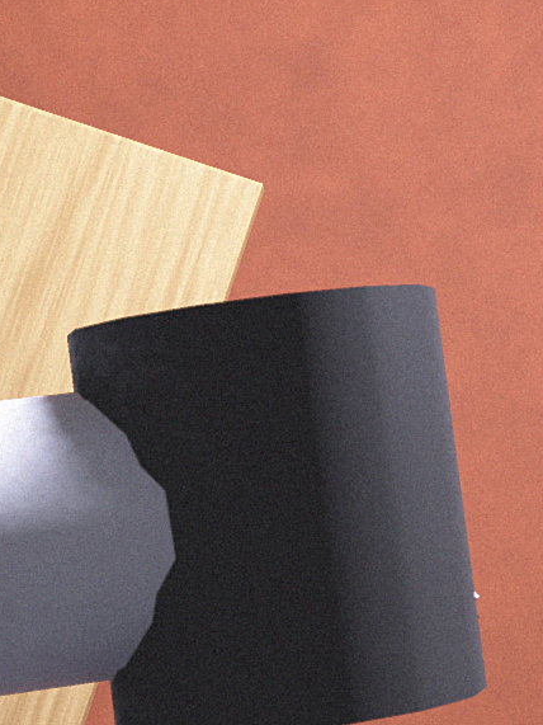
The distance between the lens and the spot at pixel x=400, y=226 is 76.8 inches.
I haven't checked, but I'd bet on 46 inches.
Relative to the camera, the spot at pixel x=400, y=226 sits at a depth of 76.8 inches.
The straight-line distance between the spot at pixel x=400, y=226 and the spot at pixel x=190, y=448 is 60.8 inches.
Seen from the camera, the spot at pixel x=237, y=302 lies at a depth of 16.3 inches.
